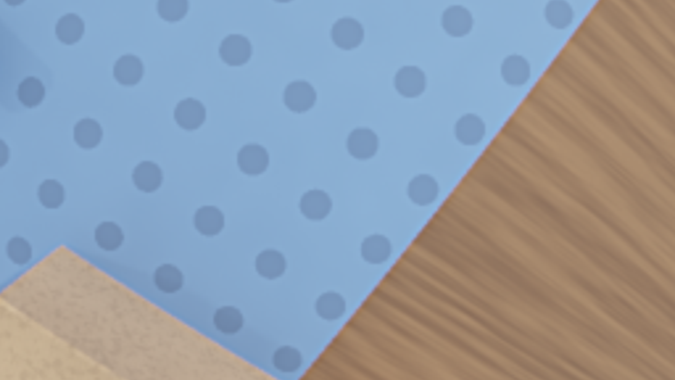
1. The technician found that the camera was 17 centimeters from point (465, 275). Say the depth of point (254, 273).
16.6 centimeters.
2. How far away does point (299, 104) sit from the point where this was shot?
15.8 centimeters.
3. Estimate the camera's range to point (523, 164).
16.5 centimeters.
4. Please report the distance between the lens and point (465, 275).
17 centimeters.
